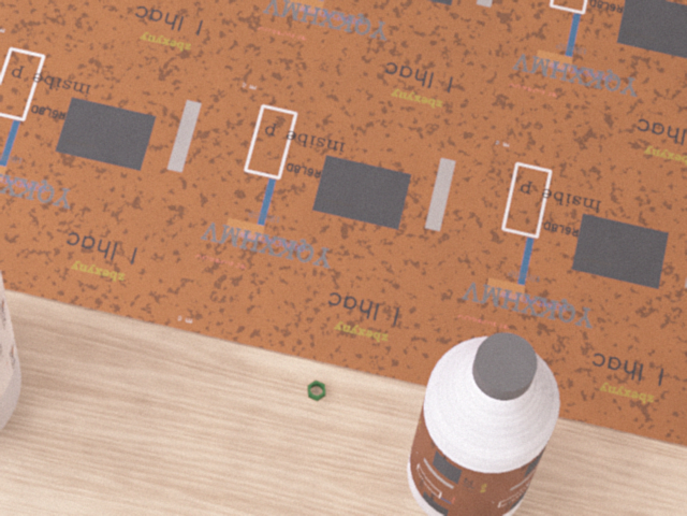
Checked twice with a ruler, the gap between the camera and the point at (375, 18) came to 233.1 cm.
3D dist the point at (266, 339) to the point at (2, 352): 96.1 cm.
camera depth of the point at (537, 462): 122.5 cm.
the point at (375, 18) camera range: 233.1 cm.
